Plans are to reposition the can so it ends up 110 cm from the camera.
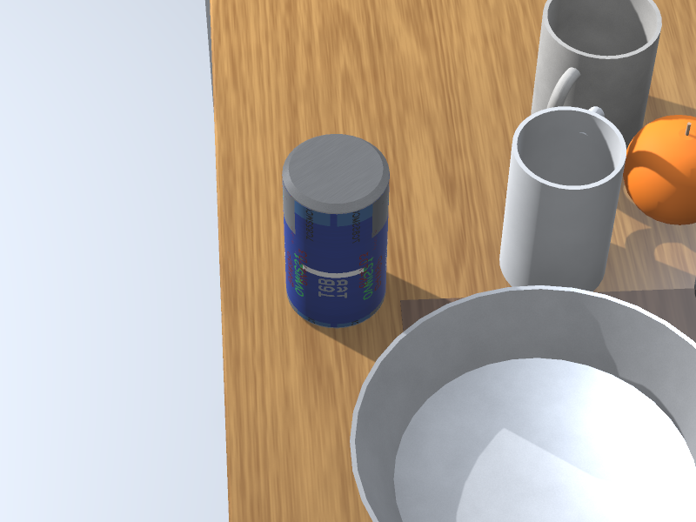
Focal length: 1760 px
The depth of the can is 107.4 cm.
